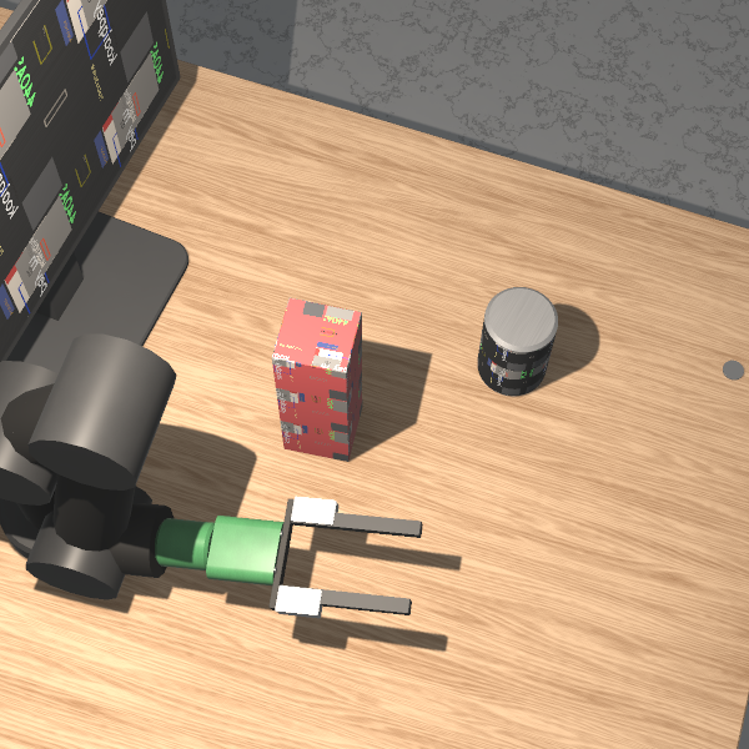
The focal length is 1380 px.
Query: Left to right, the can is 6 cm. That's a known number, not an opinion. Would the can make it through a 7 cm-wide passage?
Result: yes
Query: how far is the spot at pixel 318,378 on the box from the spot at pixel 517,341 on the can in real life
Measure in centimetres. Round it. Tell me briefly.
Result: It comes to 19 cm.
